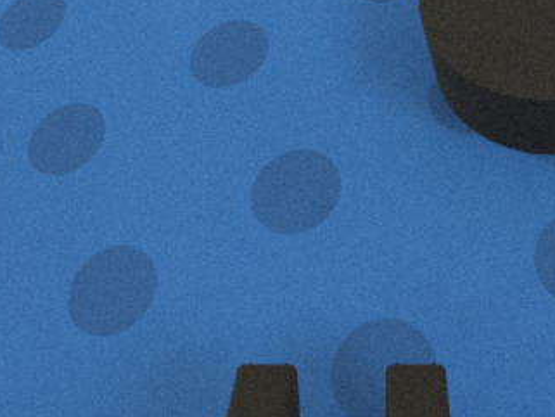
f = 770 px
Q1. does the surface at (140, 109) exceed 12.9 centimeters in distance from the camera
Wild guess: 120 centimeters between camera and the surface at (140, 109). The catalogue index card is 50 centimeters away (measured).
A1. yes

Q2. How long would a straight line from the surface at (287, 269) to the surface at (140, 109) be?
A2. ~5.7 centimeters

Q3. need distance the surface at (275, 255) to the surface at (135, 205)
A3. ~3.6 centimeters

